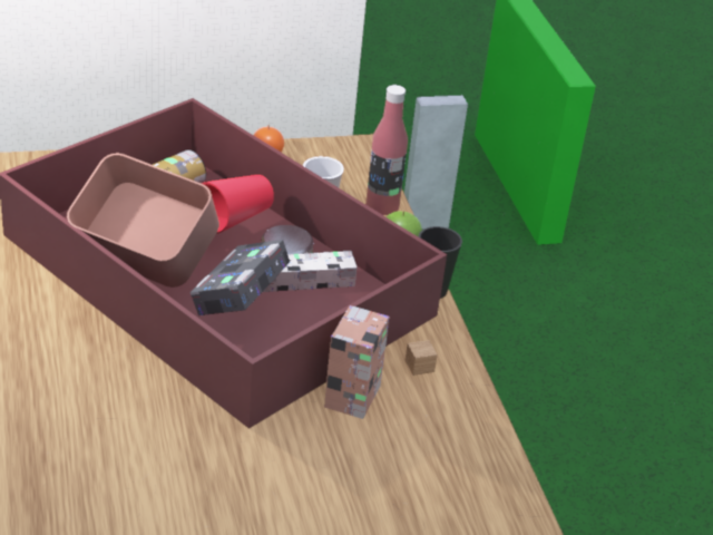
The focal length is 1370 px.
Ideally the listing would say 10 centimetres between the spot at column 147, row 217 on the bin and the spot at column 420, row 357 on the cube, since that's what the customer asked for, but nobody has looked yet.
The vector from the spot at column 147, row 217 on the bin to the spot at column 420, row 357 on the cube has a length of 49 centimetres.
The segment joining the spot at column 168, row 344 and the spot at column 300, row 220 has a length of 41 centimetres.
